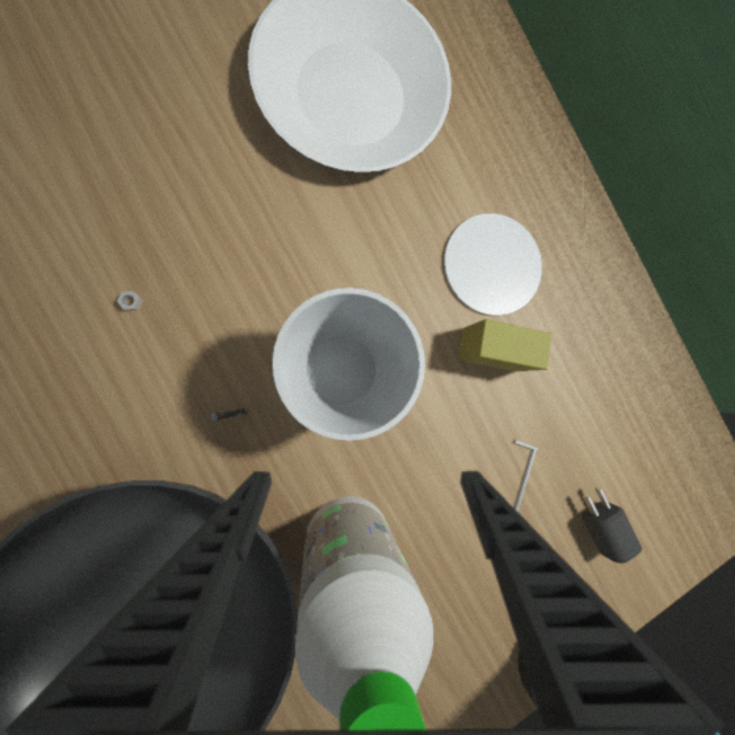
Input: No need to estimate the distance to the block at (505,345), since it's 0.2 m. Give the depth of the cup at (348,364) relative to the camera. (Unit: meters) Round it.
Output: around 0.22 m
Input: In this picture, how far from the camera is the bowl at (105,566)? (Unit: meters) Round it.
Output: around 0.19 m
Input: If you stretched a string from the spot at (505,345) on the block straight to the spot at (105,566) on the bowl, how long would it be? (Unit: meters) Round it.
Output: around 0.26 m
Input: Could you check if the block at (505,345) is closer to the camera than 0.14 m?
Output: no
